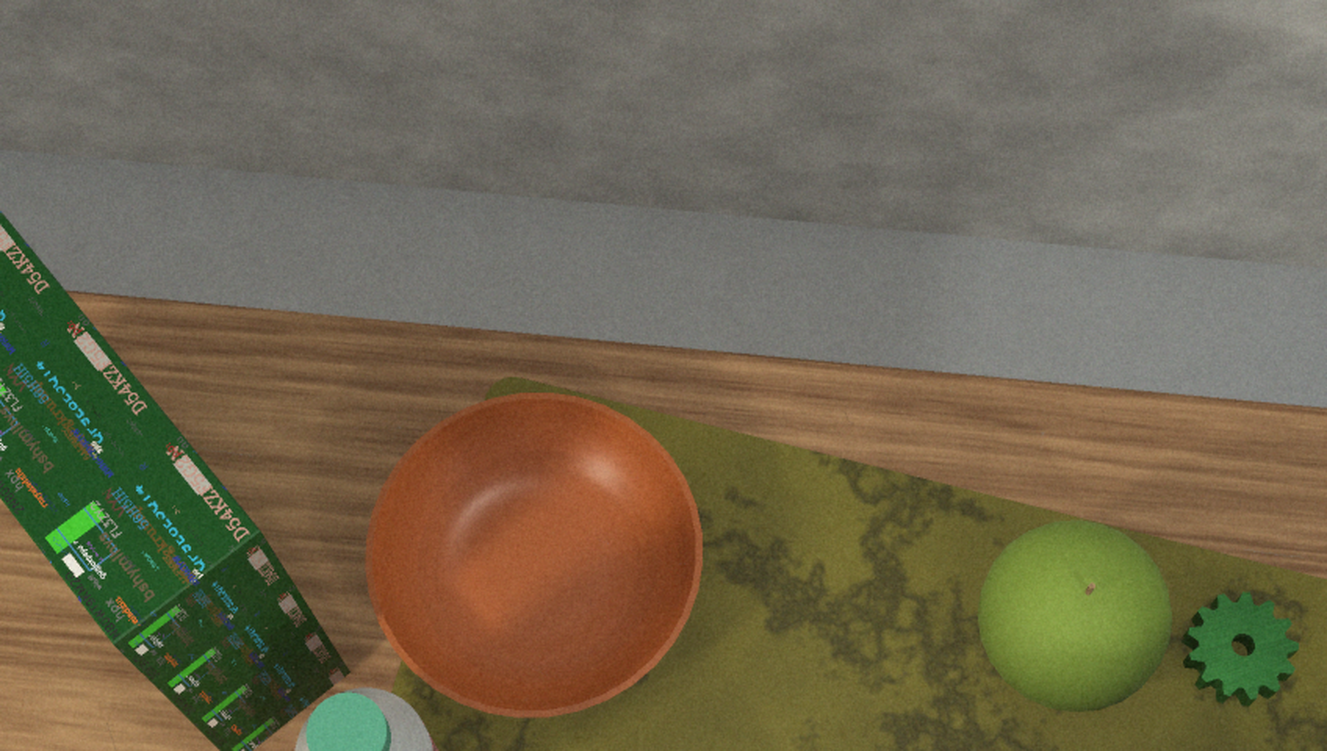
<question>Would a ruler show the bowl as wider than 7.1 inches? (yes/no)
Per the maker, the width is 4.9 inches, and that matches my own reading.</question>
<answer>No.</answer>
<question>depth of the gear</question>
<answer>33 inches.</answer>
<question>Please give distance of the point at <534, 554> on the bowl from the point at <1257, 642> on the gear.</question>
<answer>10.7 inches.</answer>
